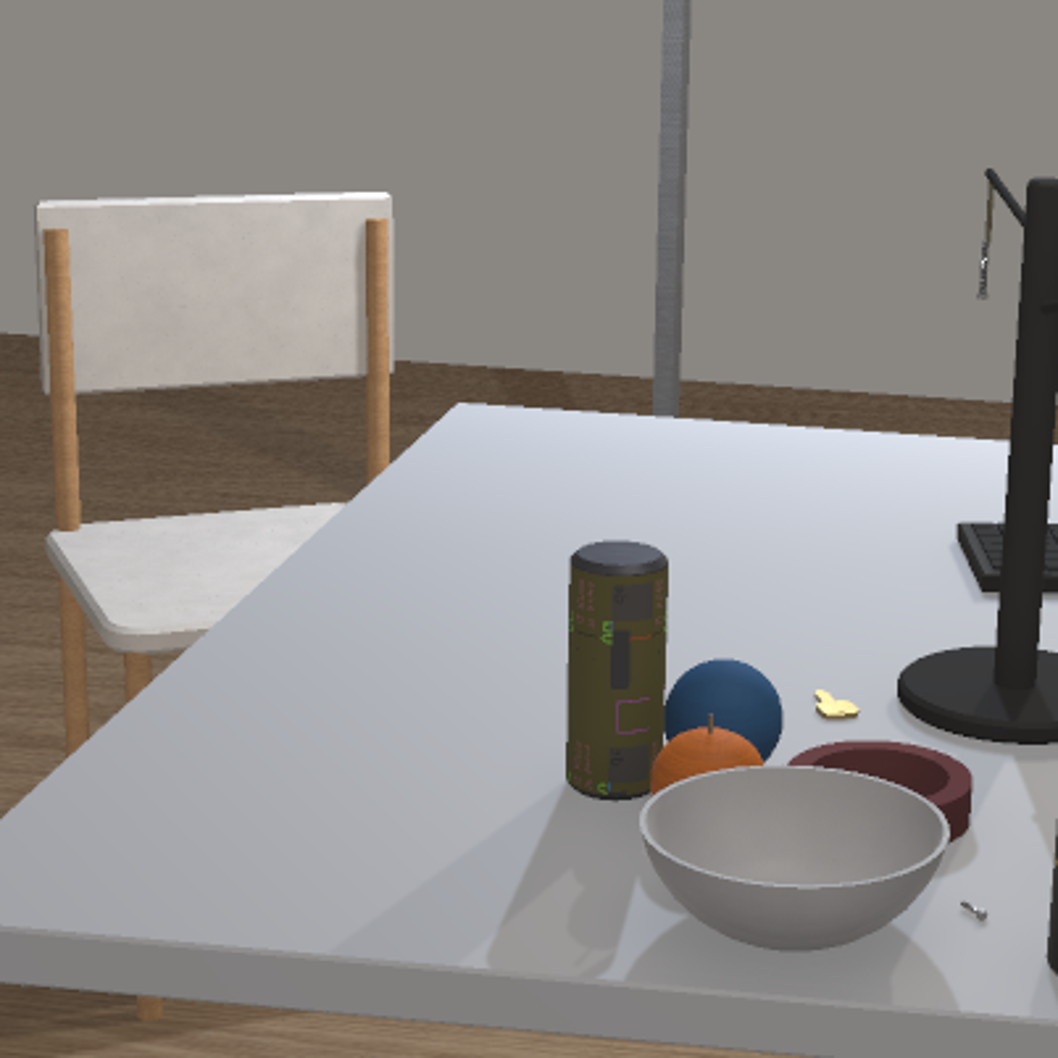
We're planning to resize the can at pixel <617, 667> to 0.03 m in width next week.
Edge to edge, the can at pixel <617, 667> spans 0.05 m.
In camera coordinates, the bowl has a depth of 1.27 m.
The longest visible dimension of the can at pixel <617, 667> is 0.14 m.
